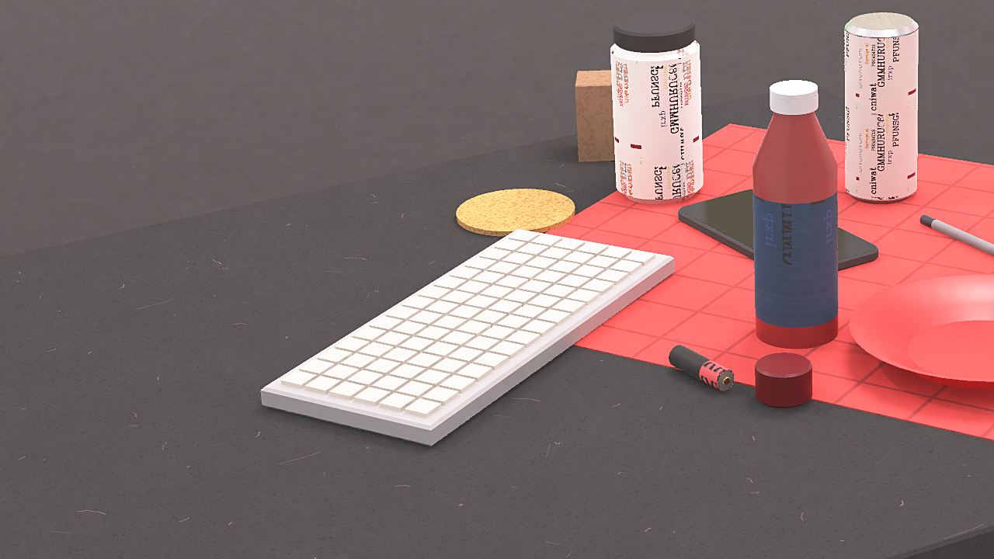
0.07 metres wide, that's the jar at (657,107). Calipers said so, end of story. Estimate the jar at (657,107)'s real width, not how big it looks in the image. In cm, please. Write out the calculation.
Physical span ≈ 7.0 cm (from the question)
There's nothing to calculate: the width is 7.0 cm.
